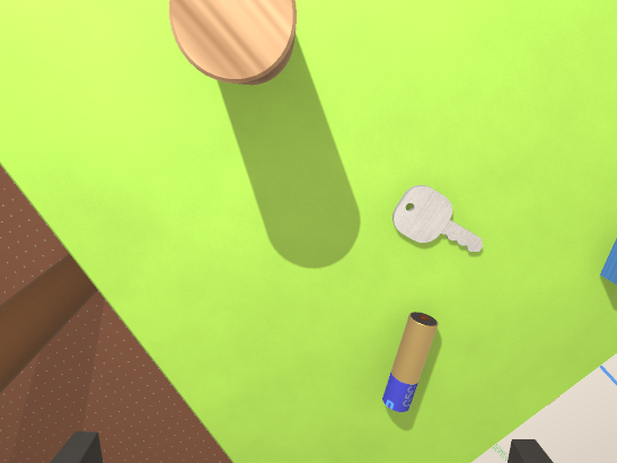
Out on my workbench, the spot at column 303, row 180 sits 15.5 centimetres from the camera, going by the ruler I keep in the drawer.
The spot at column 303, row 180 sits 15.5 centimetres from the camera.
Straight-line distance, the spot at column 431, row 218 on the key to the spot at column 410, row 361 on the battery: 5.2 centimetres.
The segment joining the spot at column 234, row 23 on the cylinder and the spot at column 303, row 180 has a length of 6.4 centimetres.
